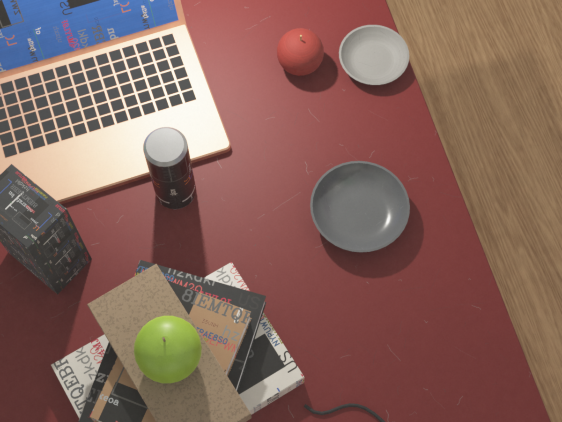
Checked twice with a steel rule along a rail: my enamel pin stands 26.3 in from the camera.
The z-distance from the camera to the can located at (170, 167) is 45.7 in.
